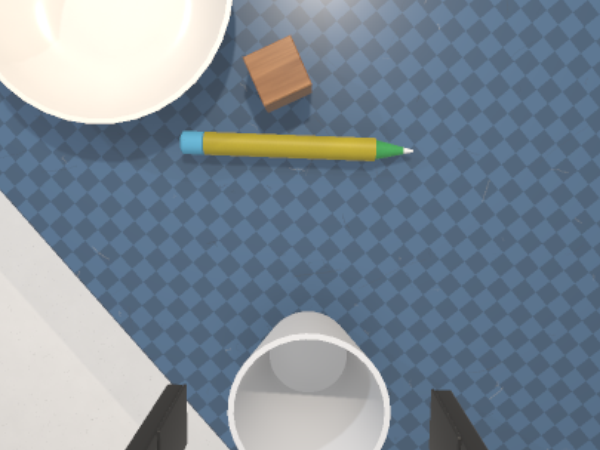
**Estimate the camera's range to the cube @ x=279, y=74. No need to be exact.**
0.27 metres.

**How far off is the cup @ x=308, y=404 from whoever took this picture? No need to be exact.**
0.3 metres.

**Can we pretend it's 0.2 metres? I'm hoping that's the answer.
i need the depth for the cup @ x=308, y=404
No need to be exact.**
0.3 metres.

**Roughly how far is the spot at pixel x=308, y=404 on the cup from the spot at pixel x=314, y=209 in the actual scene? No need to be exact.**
0.12 metres.

